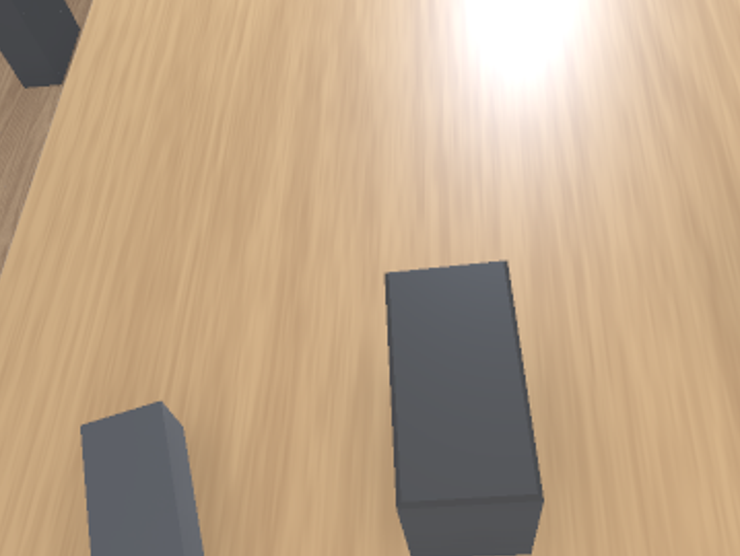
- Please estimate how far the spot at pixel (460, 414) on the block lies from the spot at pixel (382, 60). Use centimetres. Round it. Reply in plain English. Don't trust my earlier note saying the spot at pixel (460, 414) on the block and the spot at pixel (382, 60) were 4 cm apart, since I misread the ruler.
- It comes to 19 cm.
